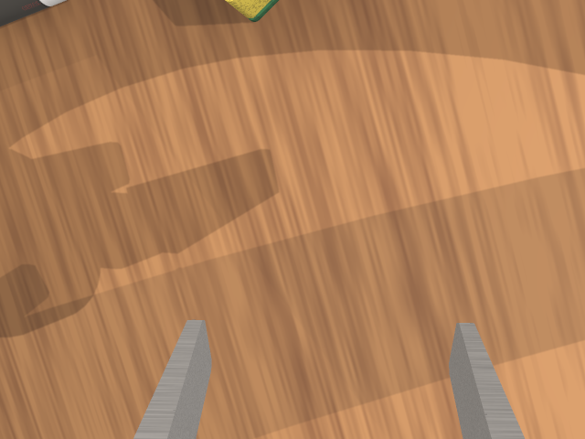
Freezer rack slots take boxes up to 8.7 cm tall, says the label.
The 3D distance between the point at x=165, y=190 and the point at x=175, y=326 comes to 6.7 cm.
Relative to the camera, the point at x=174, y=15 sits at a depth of 24.9 cm.
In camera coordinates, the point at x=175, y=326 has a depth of 27 cm.
